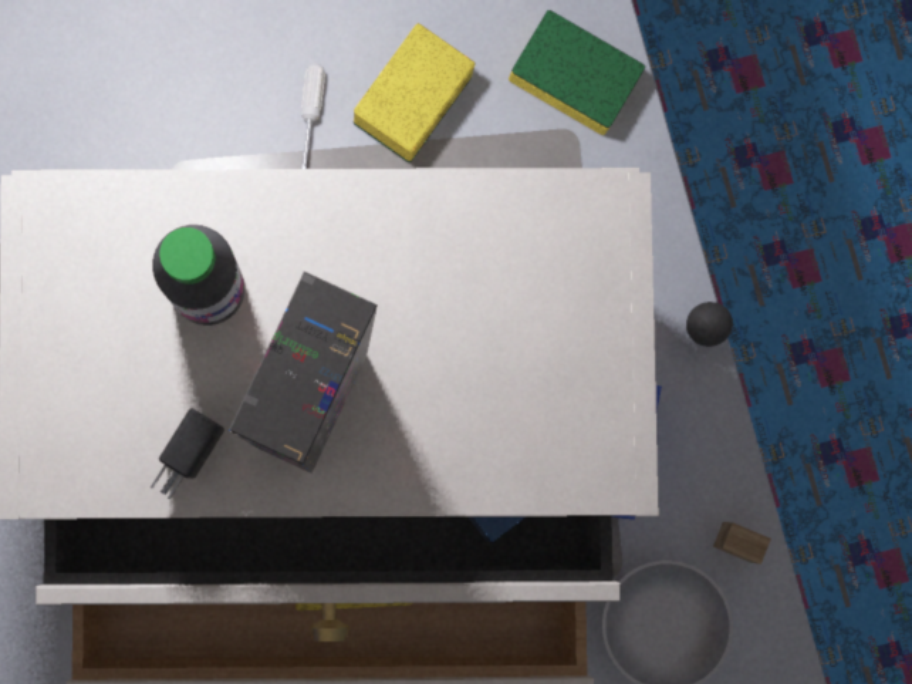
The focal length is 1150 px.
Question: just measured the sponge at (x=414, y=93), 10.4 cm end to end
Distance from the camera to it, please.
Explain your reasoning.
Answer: Real size ≈ 10.4 cm (your figure)
Endpoints: (378, 140), (448, 44)
Size in the image = √((448 − 378)² + (140 − 44)²) = 119 px
Depth = focal length × real size ÷ size in the image = 1150 × 10.4 ÷ 119 = 100.5 cm
